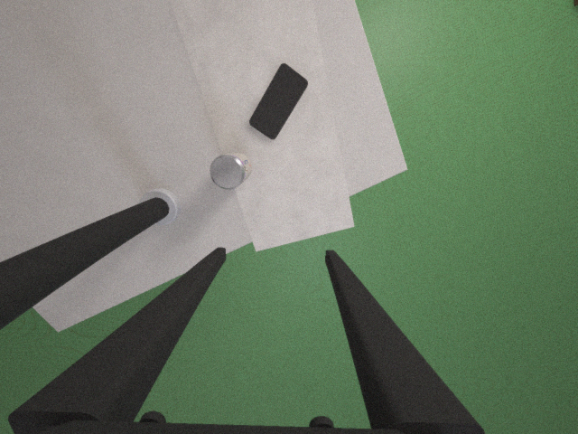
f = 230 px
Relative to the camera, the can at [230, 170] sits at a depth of 42.7 cm.
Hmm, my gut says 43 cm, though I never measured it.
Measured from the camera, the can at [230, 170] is 42.7 cm away.
